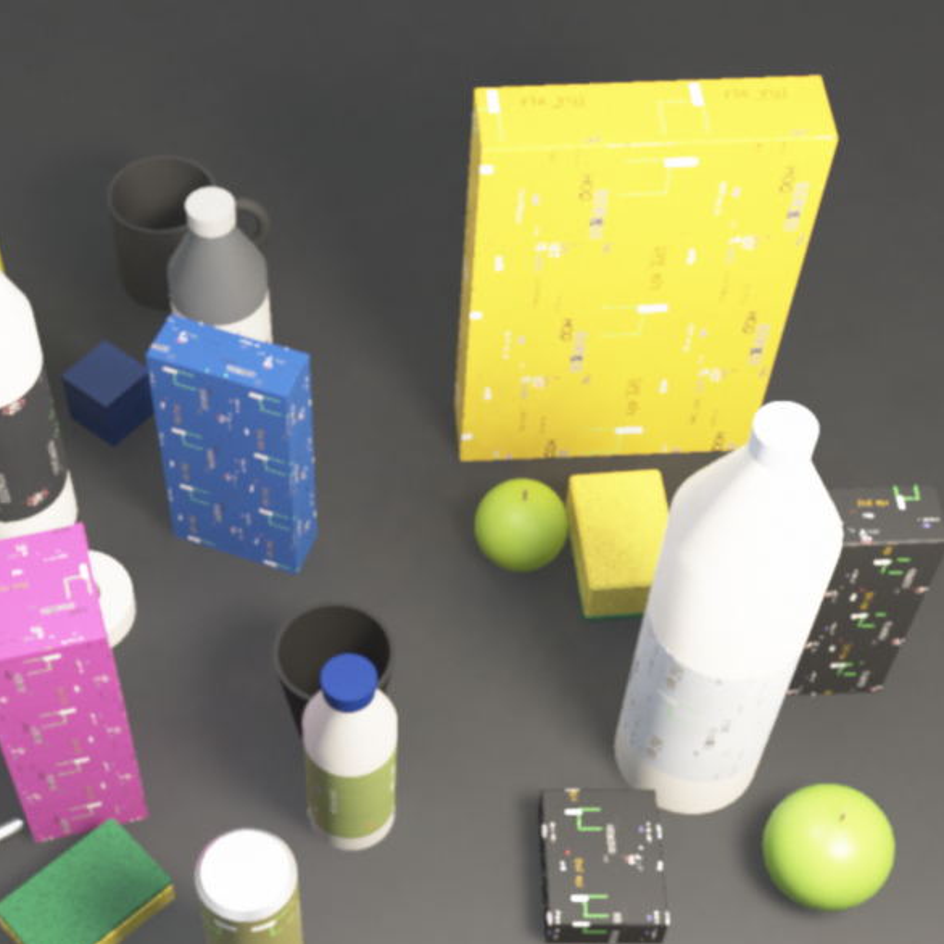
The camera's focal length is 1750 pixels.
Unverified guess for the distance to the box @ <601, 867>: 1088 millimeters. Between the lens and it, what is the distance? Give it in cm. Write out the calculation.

Actual span: about 7.1 cm
Opposite edges: (542, 866), (662, 866)
Span in pixels = 662 - 542 = 120 px
Depth = focal length * actual span / span in pixels = 1750 * 7.1 / 120 = 103.5 cm
